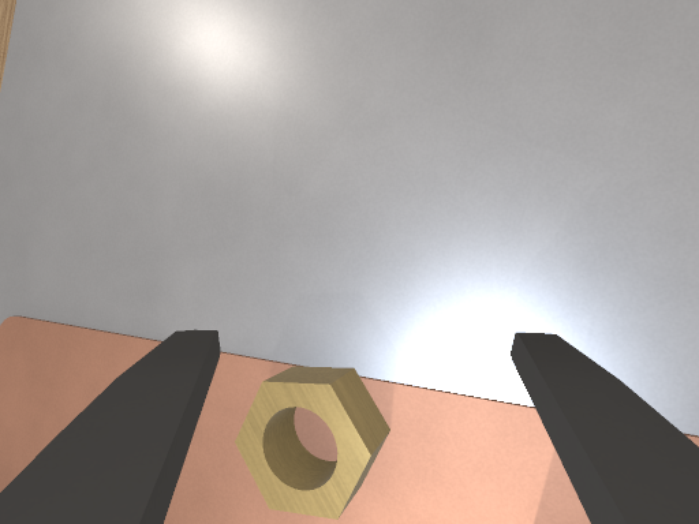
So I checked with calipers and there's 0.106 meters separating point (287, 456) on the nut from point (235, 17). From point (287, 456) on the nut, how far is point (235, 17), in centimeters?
10.6
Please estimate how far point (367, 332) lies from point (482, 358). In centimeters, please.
2.5
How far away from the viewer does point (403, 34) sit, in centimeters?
10.1
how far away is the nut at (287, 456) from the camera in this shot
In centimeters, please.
10.3
